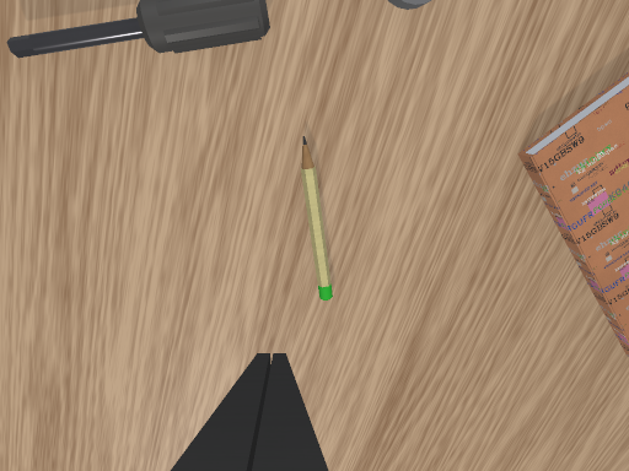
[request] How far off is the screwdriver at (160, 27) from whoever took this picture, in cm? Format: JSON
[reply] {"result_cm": 16.3}
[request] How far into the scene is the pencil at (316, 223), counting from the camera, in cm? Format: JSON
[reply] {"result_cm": 21.9}
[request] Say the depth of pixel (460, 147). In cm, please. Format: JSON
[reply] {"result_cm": 22}
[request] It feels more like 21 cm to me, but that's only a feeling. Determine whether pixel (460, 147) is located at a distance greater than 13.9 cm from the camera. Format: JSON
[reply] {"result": true}
